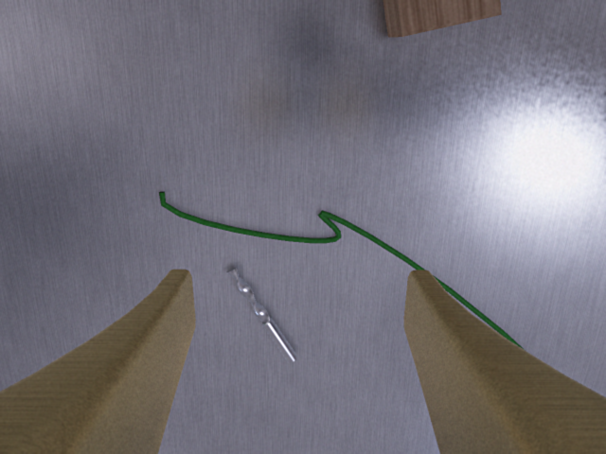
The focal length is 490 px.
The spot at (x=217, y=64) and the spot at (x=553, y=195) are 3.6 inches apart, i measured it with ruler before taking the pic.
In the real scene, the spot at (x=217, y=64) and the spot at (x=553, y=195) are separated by 3.6 inches, point to point.
